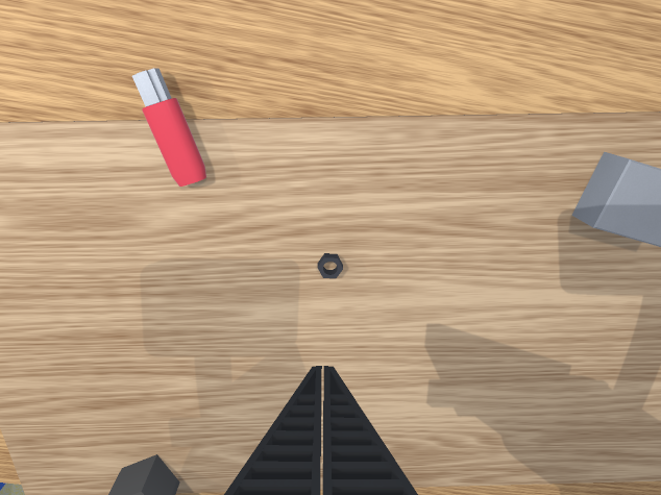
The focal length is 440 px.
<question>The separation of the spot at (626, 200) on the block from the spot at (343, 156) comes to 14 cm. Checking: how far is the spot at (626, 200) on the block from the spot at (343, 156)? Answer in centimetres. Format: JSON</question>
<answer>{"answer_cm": 14}</answer>
